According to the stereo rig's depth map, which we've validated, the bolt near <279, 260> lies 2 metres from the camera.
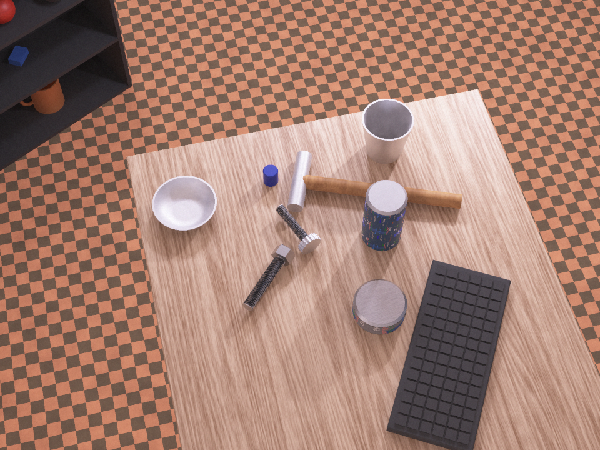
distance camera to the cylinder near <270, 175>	2.09 metres
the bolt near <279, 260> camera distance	2 metres
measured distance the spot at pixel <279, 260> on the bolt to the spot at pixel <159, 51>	1.96 metres
